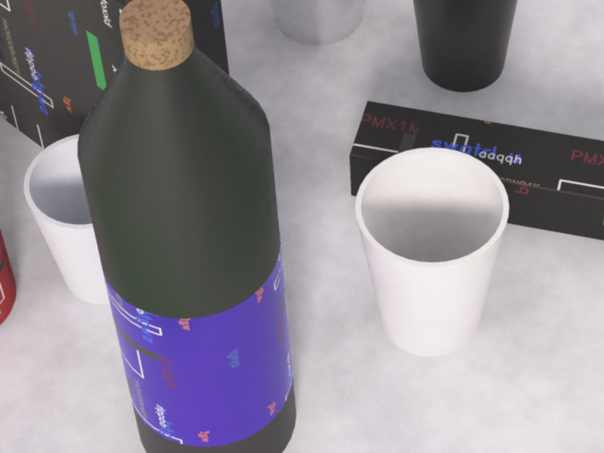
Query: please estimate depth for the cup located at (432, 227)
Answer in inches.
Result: around 40.7 inches
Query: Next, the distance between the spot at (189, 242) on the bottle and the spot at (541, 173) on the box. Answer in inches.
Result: around 12.2 inches
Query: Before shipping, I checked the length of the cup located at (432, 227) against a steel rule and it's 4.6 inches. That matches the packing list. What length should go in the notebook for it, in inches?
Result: 4.6 inches
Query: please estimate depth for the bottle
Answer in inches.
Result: around 31.9 inches
